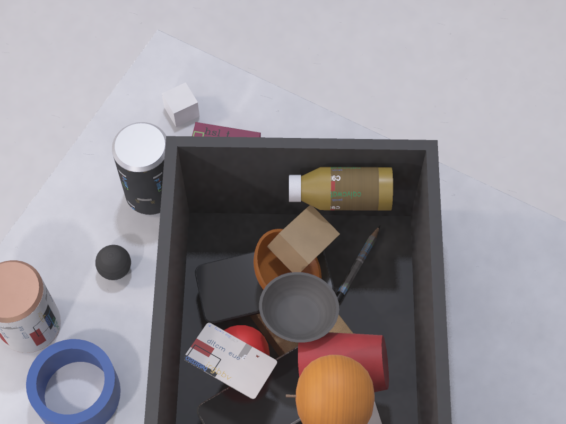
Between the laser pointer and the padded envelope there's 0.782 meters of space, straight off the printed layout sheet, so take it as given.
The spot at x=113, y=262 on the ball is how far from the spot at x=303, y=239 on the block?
0.237 meters
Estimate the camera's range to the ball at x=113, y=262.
1.272 meters
